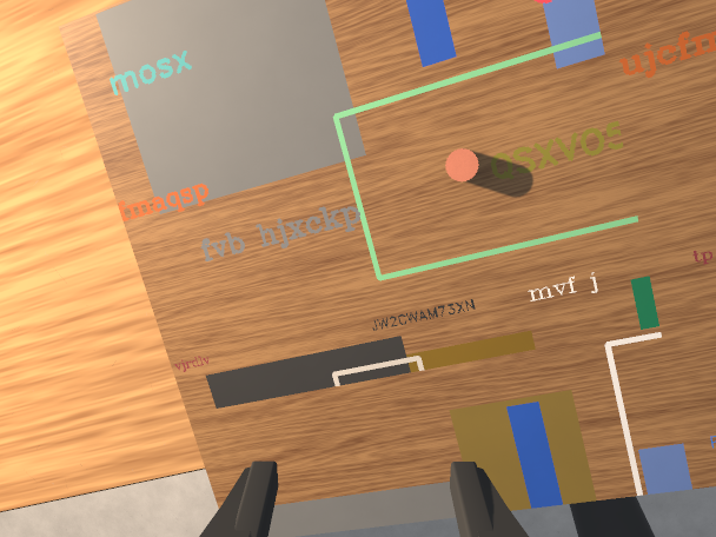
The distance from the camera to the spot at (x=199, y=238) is 42.3 centimeters.
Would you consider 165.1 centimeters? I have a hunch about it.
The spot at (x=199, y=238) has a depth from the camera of 42.3 centimeters.
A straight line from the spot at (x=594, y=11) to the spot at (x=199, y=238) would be 30.8 centimeters long.
